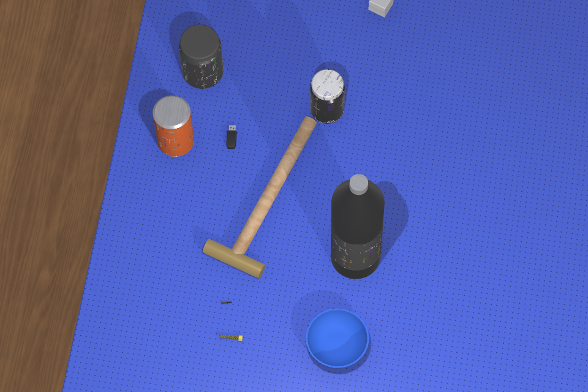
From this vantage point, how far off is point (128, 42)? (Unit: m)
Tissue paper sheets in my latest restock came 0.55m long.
Around 4.66m.
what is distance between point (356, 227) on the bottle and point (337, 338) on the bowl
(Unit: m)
It comes to 0.25m.
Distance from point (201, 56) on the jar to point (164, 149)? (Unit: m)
approx 0.18m
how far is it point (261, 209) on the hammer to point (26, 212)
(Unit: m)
Estimated: 1.09m.
